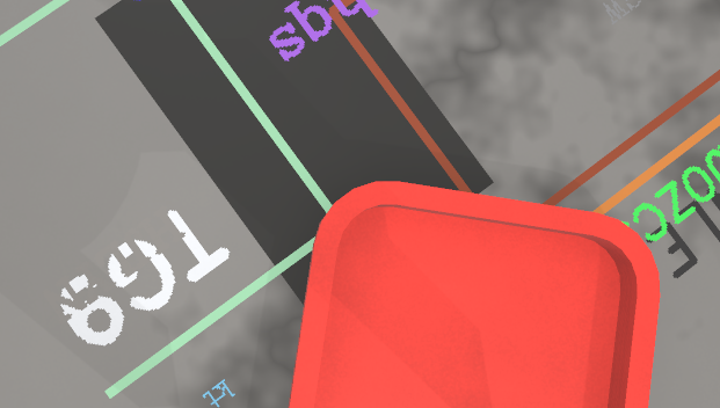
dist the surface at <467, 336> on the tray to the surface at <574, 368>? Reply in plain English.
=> Looks like 3 centimetres.
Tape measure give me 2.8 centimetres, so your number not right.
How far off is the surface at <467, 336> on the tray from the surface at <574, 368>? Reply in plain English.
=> It comes to 2.8 centimetres.
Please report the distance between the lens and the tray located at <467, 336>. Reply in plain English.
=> The depth is 15.4 centimetres.
